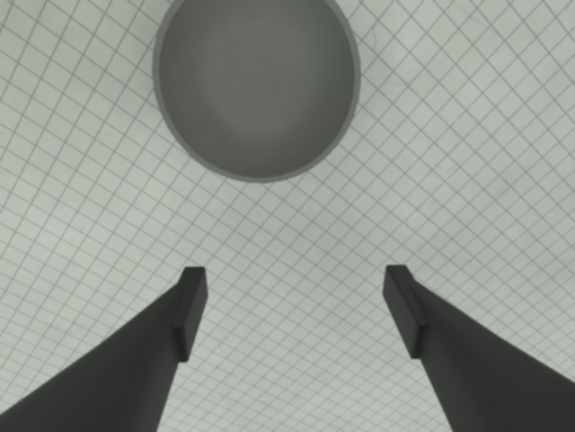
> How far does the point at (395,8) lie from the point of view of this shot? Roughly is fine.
Approx. 17 cm.
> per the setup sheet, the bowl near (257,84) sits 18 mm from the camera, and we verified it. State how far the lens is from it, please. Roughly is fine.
It looks closer to 18 cm, so I'd double-check that 18 mm.
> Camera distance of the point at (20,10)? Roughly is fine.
Approx. 16 cm.
